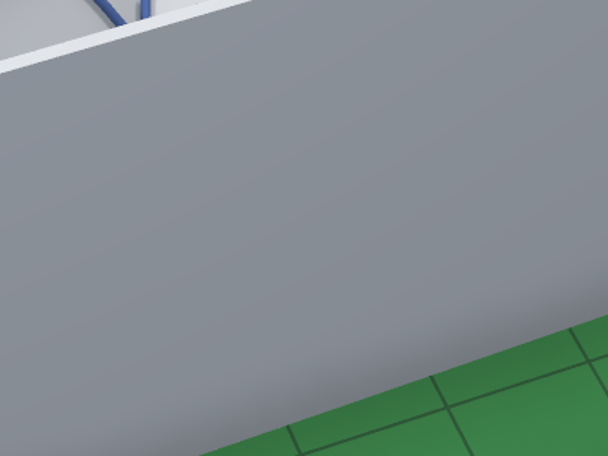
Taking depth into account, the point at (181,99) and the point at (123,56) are 1.2 inches apart.
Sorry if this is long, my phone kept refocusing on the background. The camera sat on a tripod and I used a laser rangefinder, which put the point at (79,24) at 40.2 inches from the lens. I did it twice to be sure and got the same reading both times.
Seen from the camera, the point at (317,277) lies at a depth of 32 inches.
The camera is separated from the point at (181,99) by 28.1 inches.
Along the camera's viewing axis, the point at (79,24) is 40.2 inches out.
